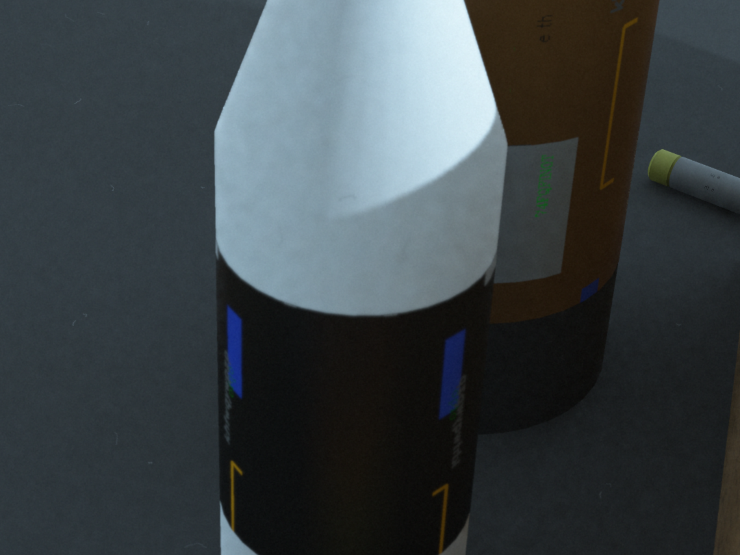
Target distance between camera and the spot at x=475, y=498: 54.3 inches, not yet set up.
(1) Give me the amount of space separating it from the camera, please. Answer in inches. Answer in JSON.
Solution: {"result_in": 18.2}
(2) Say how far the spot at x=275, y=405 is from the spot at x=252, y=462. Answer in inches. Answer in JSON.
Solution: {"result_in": 0.8}
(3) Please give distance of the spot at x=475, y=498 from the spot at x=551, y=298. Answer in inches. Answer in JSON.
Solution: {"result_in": 2.3}
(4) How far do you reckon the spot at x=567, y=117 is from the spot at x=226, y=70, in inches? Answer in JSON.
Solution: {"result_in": 9.8}
